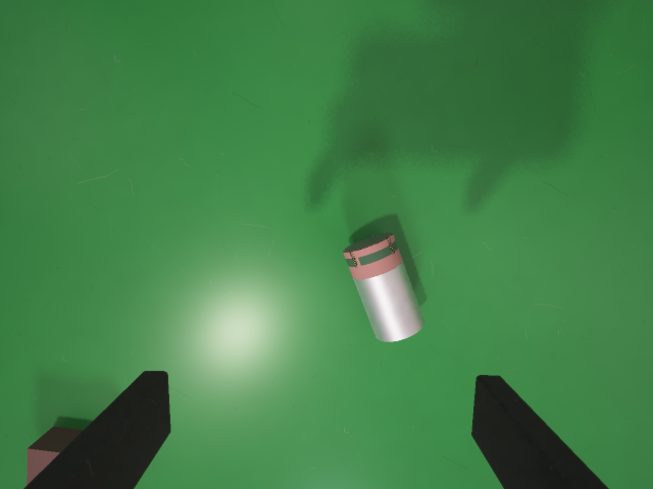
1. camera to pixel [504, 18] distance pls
21.4 centimeters
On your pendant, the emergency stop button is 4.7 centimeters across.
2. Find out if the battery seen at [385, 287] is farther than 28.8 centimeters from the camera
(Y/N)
N
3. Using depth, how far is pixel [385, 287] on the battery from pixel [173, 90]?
18.1 centimeters
